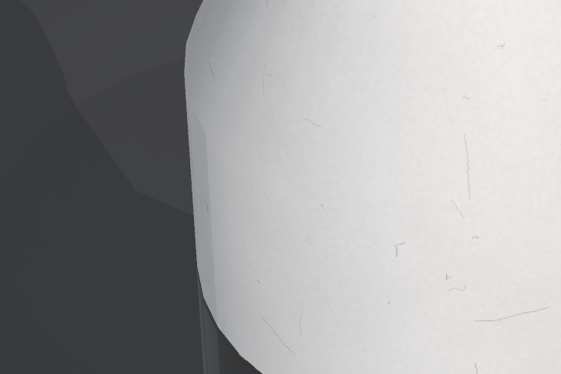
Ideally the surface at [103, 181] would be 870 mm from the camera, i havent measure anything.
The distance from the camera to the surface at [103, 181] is 676 mm.
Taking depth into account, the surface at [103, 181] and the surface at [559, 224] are 300 mm apart.
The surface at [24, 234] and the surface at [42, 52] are 59 mm apart.
